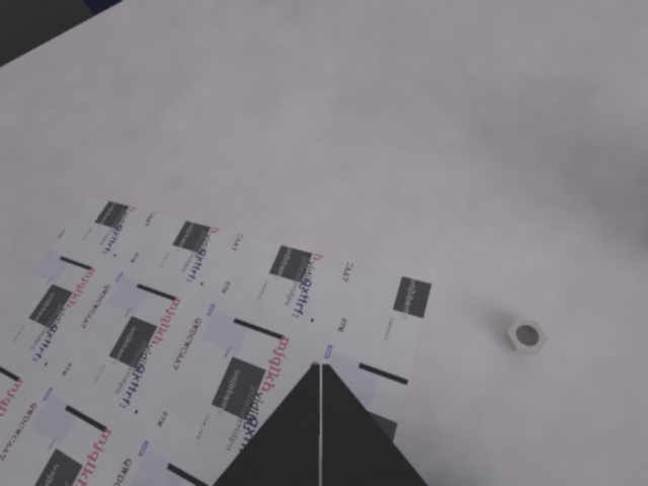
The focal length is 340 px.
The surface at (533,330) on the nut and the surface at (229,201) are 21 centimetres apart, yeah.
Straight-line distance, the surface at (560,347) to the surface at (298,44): 32.3 centimetres.
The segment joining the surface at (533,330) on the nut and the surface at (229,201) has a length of 21 centimetres.
